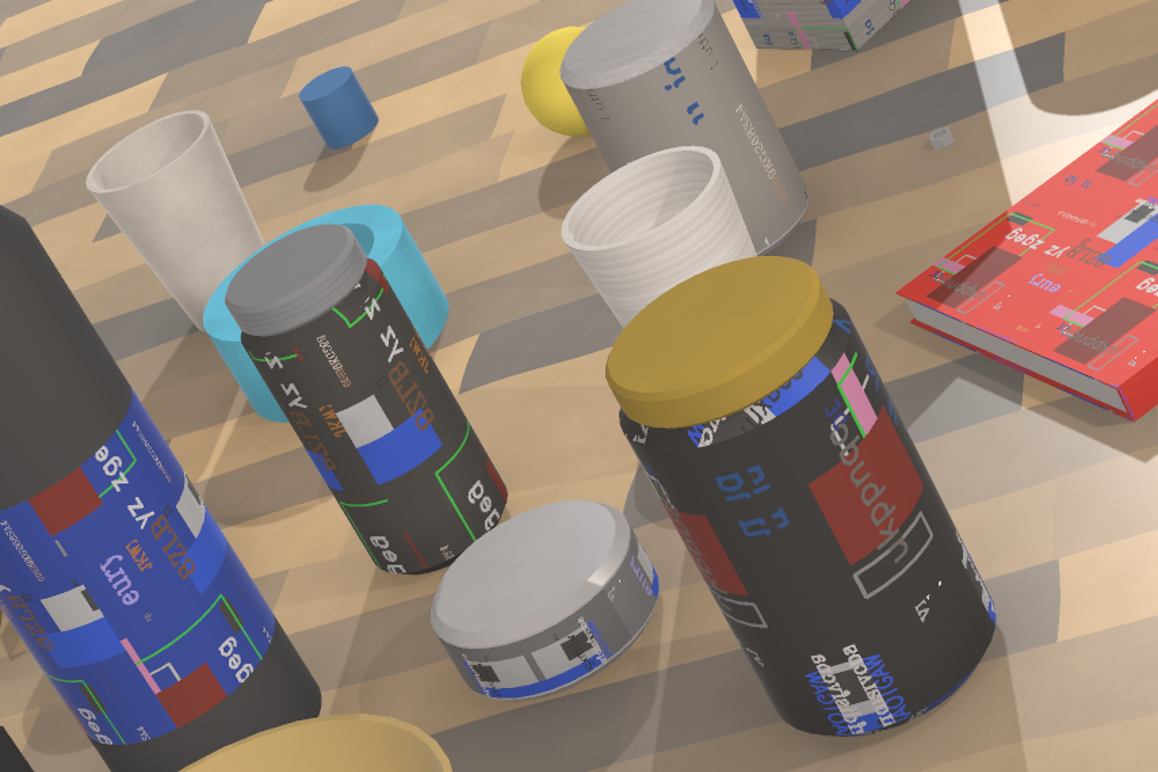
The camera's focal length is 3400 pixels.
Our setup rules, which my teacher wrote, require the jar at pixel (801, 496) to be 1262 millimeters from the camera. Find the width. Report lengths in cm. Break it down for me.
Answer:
Depth ≈ 114.2 cm
Edges: (691, 554), (912, 442)
Apparent size = √((912 − 691)² + (554 − 442)²) = 248 px
Real size = depth × apparent size / focal length = 114.2 × 248 / 3400 = 8.3 cm
